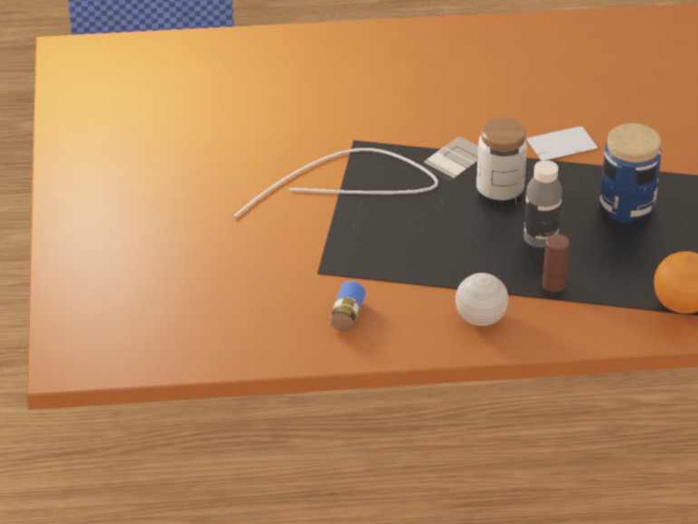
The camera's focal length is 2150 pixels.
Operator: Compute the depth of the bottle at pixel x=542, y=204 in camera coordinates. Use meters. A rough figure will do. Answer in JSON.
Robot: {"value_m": 2.8}
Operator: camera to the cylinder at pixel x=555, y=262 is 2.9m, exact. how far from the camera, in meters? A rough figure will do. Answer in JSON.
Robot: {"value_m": 2.9}
